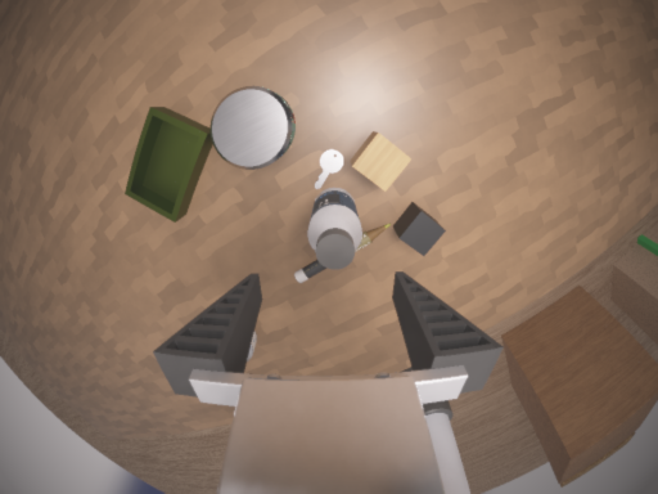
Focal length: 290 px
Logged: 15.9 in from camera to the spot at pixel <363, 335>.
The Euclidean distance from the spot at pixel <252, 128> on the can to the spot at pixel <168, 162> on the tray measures 4.9 in.
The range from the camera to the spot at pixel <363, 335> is 15.9 in.
